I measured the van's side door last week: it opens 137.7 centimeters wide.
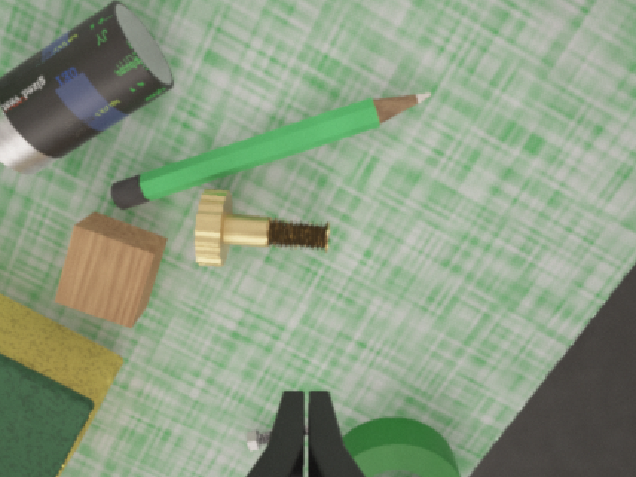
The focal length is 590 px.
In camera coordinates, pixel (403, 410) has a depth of 25.7 centimeters.
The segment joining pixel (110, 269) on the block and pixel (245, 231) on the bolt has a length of 5.4 centimeters.
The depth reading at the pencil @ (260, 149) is 21.3 centimeters.
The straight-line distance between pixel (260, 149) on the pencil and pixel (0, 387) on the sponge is 12.9 centimeters.
